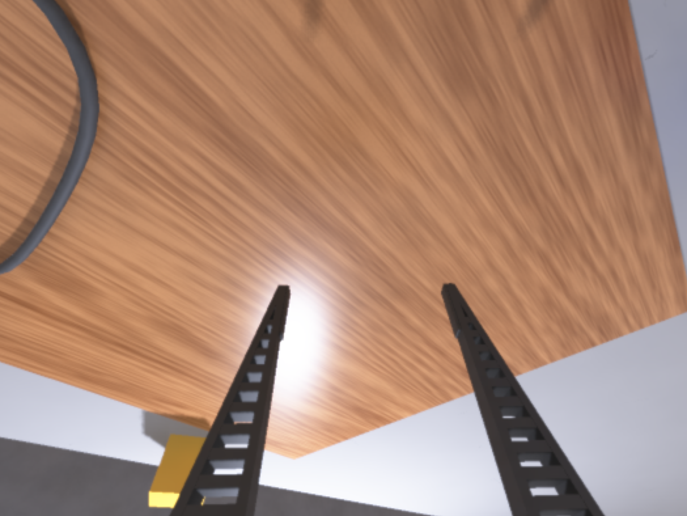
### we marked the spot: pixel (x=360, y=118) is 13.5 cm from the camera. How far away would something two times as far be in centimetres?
27

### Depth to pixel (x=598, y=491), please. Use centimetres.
53.9

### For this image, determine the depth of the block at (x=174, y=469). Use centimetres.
32

